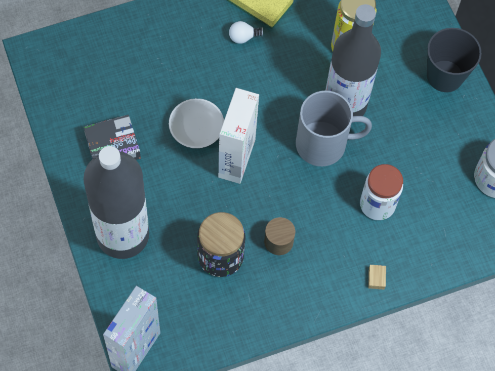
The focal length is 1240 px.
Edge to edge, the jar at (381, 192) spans 0.06 meters.
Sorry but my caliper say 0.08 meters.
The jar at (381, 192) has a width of 0.08 meters.
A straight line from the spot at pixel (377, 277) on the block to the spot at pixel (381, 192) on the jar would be 0.2 meters long.
